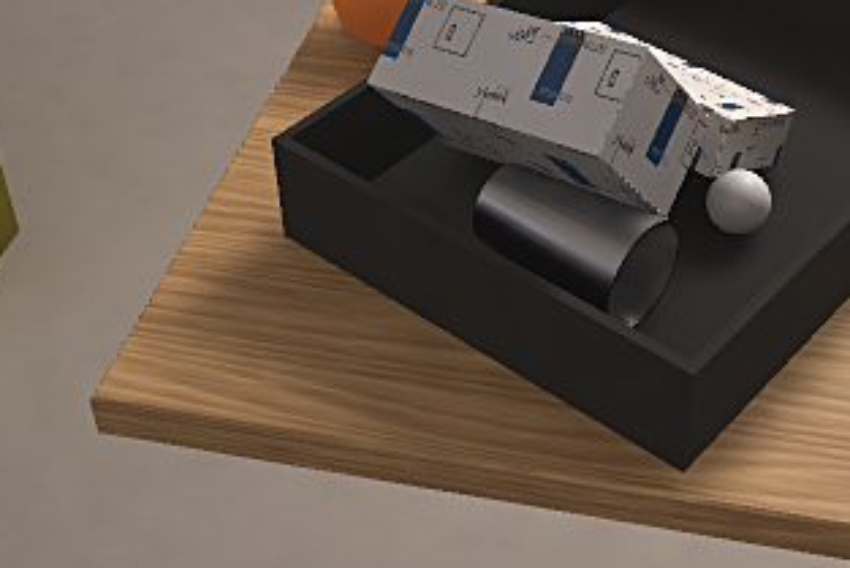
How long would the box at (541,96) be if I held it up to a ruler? Roughly 18.8 cm.
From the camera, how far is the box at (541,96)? Roughly 81.7 cm.
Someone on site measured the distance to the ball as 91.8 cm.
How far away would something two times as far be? 183.6 cm.
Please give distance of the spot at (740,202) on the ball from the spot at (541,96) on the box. Roughly 16.3 cm.
